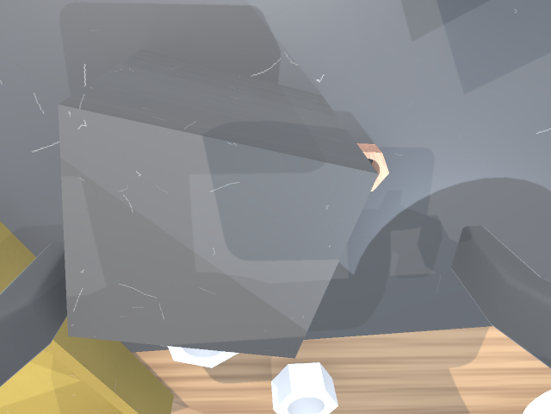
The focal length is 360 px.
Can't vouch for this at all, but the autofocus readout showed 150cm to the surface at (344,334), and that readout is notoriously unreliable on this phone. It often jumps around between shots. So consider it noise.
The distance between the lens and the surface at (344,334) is 15.5cm.
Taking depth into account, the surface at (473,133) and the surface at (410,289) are 6.5cm apart.
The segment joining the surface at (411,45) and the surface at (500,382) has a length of 18.3cm.
